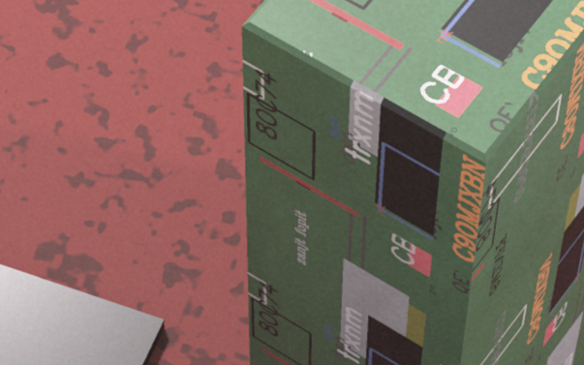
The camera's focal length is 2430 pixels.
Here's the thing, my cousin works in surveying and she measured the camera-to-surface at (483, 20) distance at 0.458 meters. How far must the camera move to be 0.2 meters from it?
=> 0.258 meters
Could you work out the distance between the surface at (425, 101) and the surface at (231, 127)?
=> 0.279 meters
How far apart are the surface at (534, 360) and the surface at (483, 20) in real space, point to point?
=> 0.13 meters
